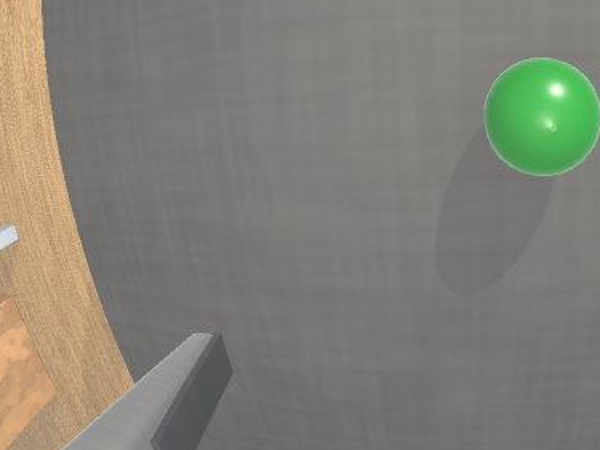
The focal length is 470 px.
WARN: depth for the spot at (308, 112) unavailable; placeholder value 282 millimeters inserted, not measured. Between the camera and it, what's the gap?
The distance from the camera to the spot at (308, 112) is 146 millimeters.

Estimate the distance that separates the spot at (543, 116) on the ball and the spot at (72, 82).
In the real scene, the spot at (543, 116) on the ball and the spot at (72, 82) are separated by 176 millimeters, point to point.

